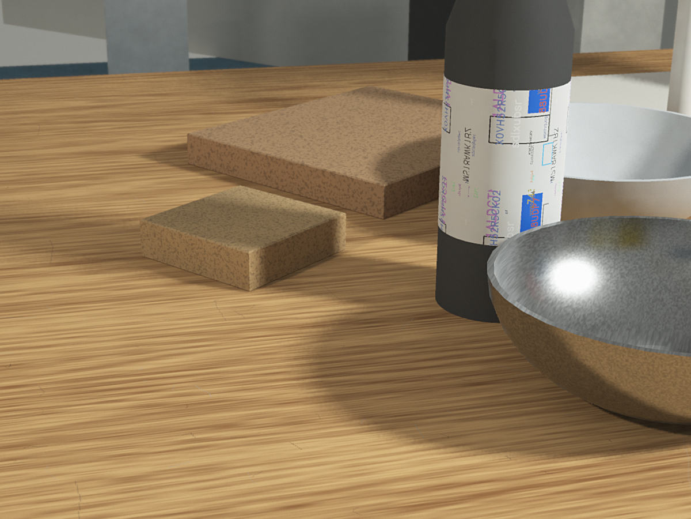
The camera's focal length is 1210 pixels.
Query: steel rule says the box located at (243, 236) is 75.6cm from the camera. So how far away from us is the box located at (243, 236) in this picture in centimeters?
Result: 75.6cm
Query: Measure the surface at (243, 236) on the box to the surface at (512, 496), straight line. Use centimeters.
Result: ~29cm
